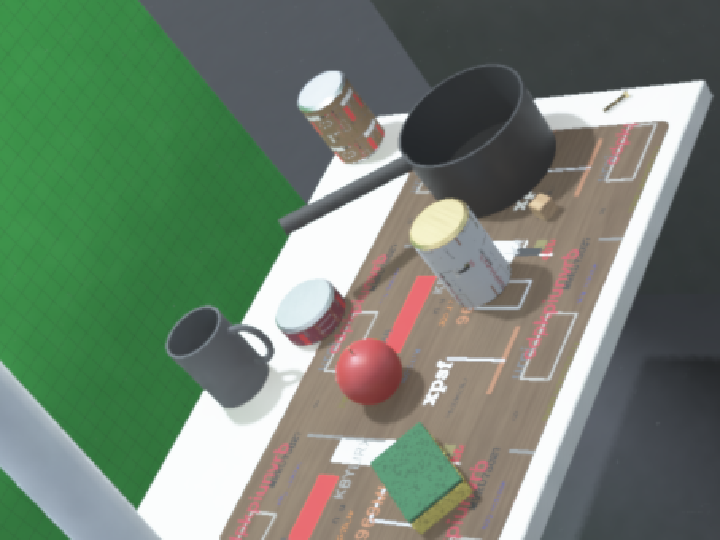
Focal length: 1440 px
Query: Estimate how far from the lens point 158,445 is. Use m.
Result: 2.04 metres
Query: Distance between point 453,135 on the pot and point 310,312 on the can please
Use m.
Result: 0.3 metres
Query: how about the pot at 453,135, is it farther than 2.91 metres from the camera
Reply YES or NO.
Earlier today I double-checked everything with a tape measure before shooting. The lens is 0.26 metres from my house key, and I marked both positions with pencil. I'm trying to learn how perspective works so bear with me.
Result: NO
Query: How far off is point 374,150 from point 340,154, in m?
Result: 0.05 metres
